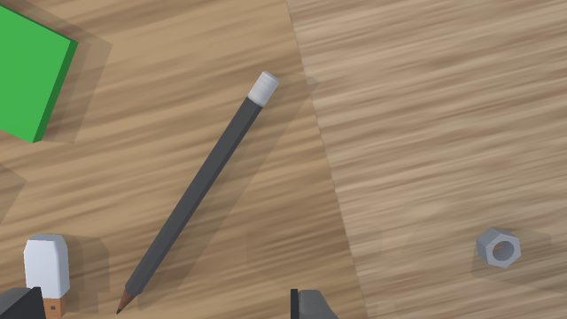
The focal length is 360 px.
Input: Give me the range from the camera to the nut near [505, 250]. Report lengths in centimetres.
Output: 18 centimeters
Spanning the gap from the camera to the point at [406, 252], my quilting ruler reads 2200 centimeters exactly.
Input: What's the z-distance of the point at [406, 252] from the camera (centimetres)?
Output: Roughly 18 centimeters. The 2200 centimeters figure must have the wrong number or unit.
